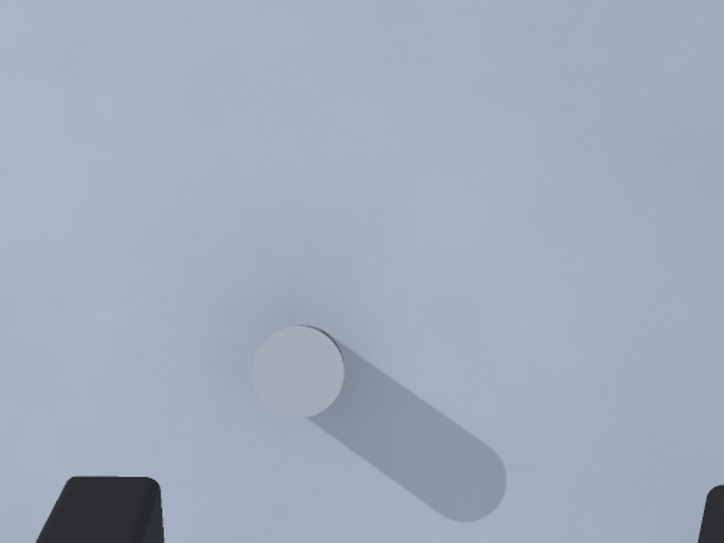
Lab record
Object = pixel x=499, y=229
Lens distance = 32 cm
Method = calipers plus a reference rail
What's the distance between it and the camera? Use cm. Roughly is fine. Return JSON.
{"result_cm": 32}

